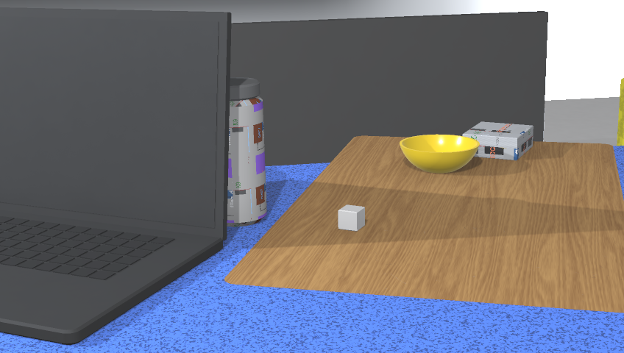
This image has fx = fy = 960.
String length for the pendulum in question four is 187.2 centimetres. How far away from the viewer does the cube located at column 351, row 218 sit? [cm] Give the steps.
Physical size ≈ 2.6 cm
Opposite edges: (338, 218), (364, 218)
Size in the image = 364 - 338 = 26 px
Depth = focal length × physical size / size in the image = 960 × 2.6 / 26 = 96.0 cm
